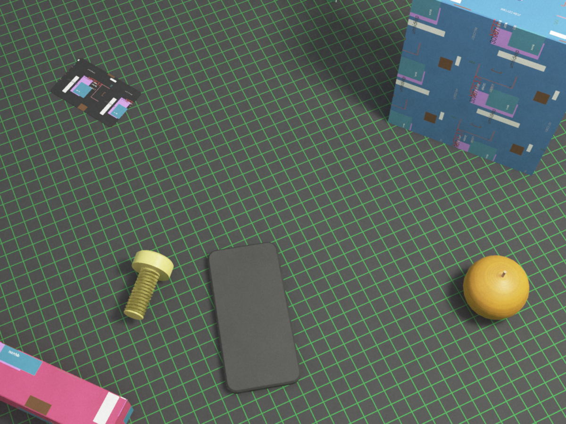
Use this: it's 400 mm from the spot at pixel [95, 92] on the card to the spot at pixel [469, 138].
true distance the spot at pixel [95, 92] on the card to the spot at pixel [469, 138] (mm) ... 400
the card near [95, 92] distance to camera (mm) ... 946
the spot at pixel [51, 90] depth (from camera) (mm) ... 947
